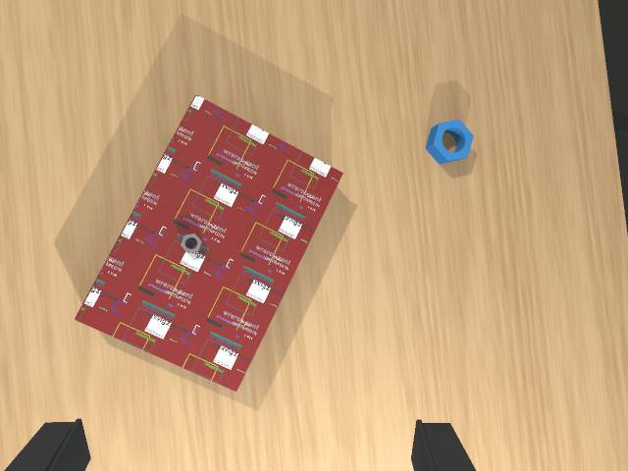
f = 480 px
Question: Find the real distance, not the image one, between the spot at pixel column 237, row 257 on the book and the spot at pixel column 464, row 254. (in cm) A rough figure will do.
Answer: 20

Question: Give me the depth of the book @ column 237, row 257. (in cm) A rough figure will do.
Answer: 35

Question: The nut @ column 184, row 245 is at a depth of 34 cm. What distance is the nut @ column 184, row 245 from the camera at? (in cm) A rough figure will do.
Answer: 34

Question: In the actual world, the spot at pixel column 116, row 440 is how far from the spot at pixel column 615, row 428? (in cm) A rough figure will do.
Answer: 43

